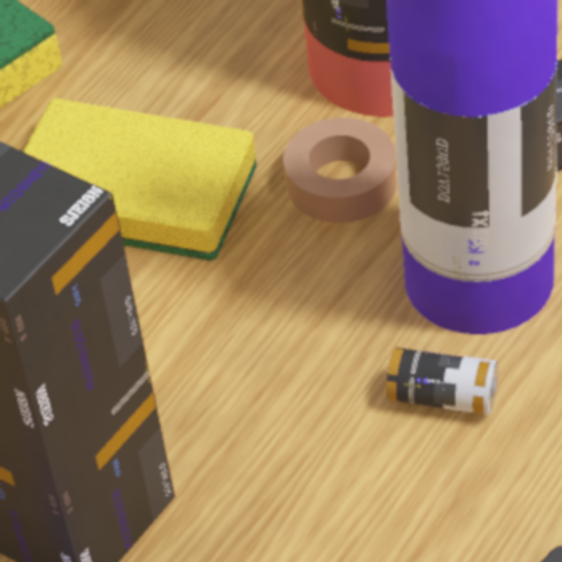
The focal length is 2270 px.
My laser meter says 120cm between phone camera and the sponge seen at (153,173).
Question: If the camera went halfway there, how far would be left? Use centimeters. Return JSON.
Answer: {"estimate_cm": 60}

